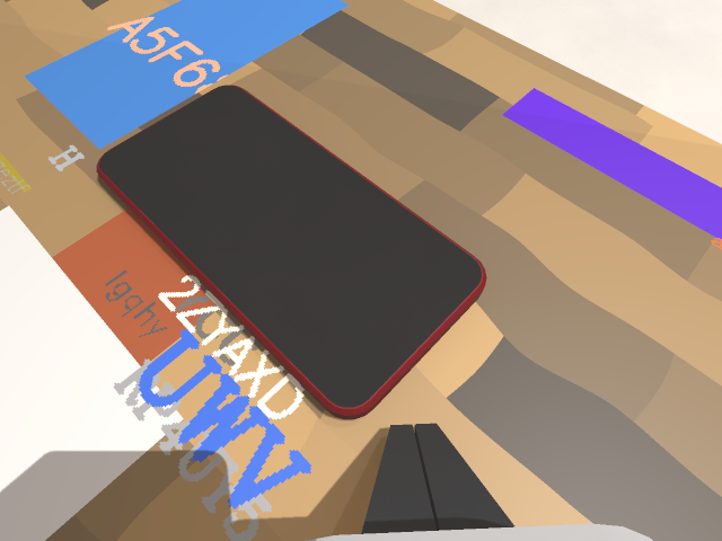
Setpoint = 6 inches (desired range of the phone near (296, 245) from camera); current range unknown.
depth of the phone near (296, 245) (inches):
7
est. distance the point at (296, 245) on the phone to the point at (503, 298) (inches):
3
